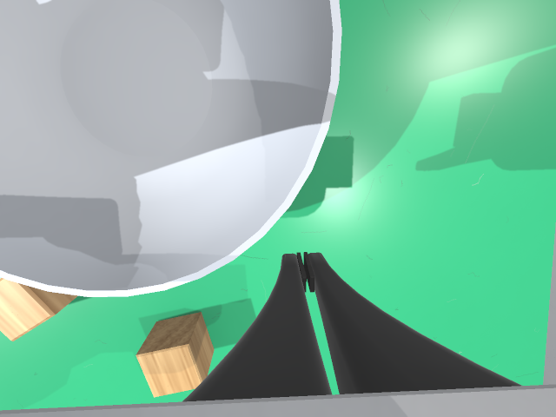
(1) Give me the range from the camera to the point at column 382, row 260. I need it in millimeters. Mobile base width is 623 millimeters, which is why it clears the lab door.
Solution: 174 millimeters
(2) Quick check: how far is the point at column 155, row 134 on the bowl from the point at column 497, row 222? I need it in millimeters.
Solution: 208 millimeters
